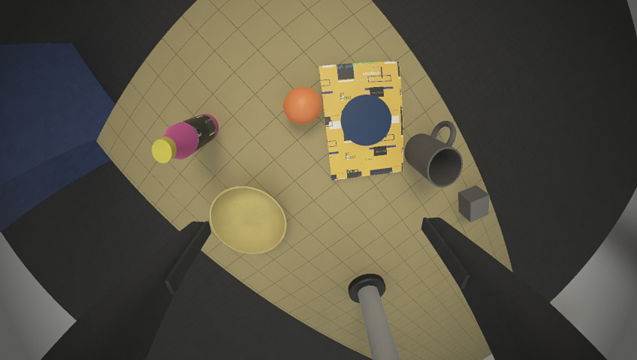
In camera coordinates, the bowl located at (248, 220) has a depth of 46.4 cm.
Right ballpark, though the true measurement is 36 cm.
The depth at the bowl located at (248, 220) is 36 cm.
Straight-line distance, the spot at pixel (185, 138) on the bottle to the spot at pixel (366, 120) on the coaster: 21.4 cm.
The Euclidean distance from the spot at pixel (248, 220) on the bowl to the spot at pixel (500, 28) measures 134.6 cm.
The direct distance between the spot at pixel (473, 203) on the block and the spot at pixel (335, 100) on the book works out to 26.1 cm.
